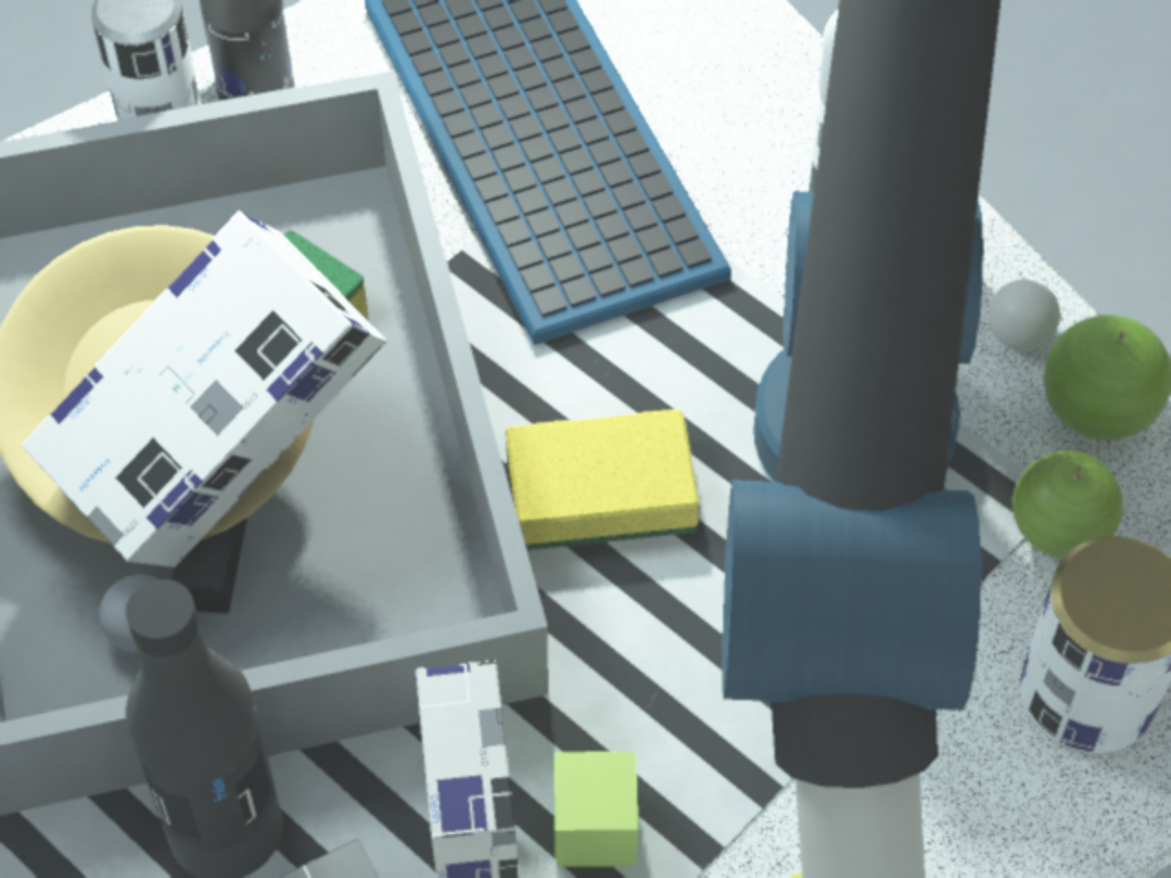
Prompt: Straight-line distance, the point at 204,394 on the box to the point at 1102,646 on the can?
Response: 47.6 cm

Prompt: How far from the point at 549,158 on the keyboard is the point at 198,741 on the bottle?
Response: 51.4 cm

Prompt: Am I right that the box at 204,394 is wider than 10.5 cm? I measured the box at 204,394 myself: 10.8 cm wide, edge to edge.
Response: Yes

